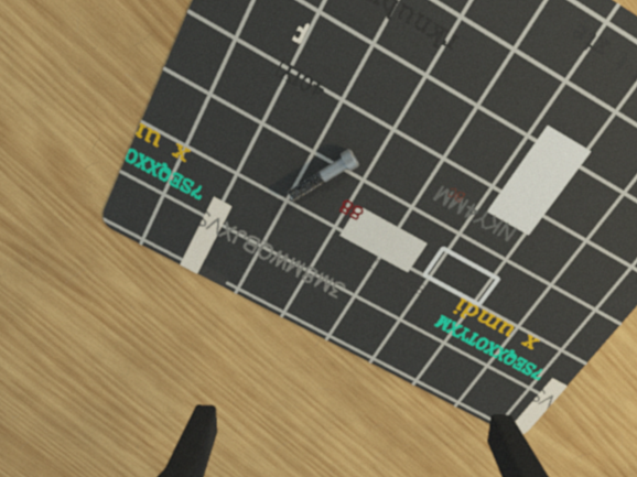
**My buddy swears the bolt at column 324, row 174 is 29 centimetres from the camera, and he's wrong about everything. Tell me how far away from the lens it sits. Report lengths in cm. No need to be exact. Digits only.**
33

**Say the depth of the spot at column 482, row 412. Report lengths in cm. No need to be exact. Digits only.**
40

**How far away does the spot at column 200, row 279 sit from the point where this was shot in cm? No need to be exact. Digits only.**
37

